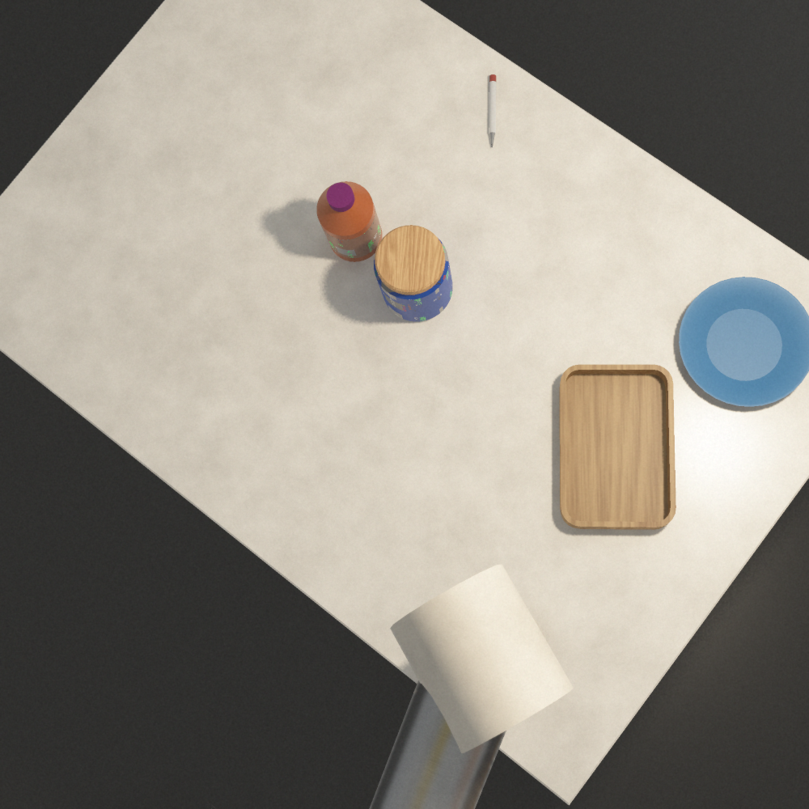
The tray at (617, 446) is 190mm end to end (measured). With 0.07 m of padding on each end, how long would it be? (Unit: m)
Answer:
0.33 m
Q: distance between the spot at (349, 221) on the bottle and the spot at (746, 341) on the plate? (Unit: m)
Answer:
~0.48 m
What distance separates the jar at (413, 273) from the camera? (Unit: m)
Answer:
~1.4 m
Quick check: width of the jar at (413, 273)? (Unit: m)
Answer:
~0.08 m
